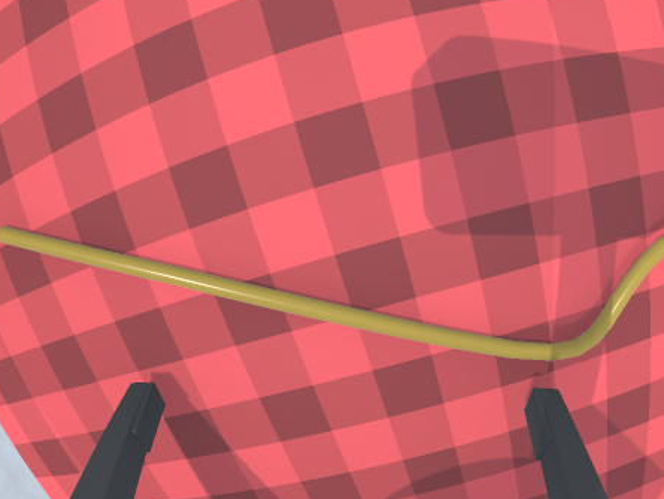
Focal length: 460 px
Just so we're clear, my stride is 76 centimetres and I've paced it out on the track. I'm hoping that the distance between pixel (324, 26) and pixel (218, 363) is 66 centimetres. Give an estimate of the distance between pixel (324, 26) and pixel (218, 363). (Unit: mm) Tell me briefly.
About 96 mm, straight-line.
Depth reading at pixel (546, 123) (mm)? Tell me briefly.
It's roughly 107 mm from the lens.
